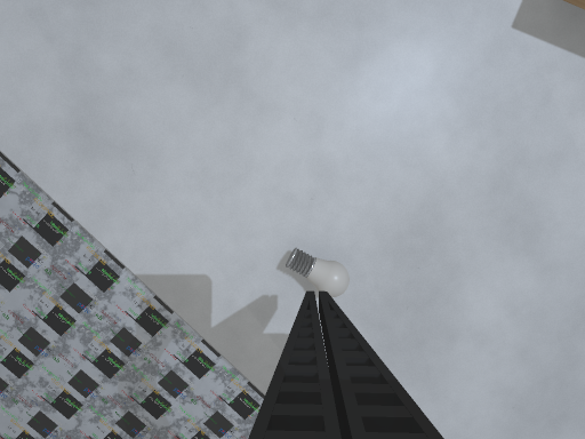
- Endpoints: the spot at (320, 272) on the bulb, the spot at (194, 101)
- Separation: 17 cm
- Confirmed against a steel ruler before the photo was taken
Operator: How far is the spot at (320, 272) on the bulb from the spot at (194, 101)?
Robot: 17 cm
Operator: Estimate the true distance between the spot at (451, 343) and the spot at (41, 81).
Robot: 41.1 cm
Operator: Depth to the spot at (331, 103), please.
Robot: 21.5 cm
